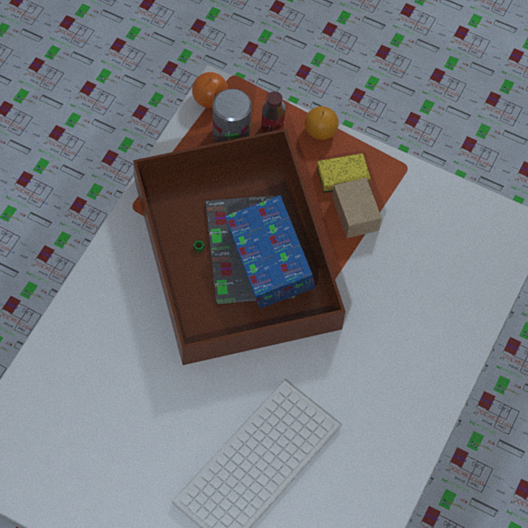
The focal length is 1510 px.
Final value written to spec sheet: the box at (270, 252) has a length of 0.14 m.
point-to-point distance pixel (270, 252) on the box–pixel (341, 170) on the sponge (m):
0.2
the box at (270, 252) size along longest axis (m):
0.14
